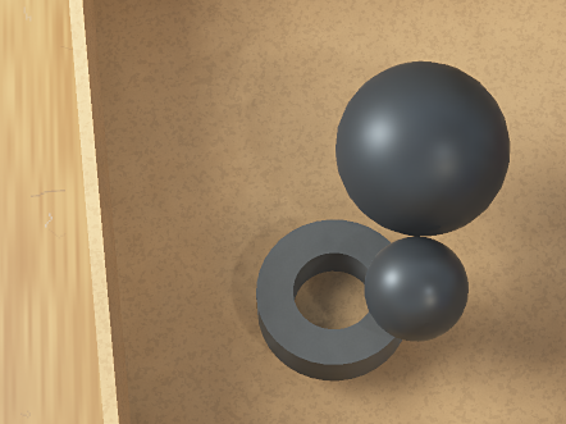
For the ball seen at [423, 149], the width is 2.5 inches.
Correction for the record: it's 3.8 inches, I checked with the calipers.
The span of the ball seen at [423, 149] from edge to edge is 3.8 inches.
